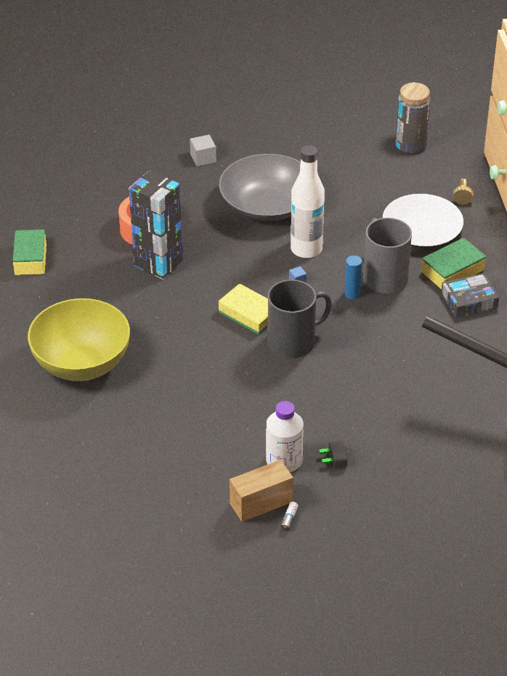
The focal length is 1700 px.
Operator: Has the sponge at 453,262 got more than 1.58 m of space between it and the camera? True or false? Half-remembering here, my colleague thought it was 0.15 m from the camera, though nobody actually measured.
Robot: True.
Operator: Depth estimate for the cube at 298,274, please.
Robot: ~3.13 m.
